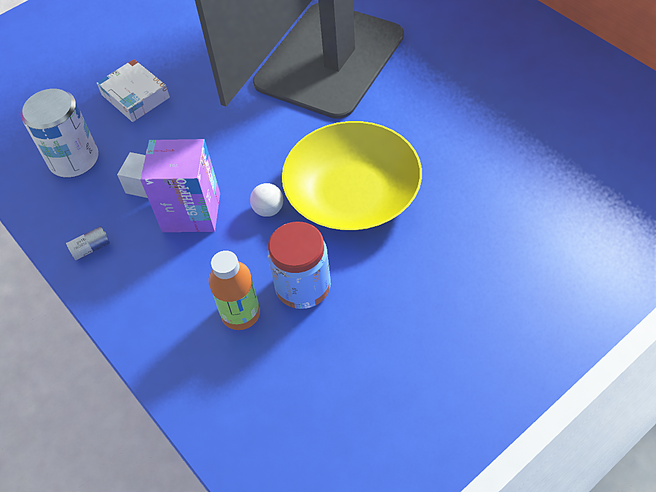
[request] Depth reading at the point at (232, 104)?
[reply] 118.2 centimeters.
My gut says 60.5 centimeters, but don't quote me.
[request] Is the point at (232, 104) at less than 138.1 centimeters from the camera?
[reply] Yes.
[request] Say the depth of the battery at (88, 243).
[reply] 102.5 centimeters.
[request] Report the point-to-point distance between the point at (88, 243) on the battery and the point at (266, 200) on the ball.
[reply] 24.1 centimeters.
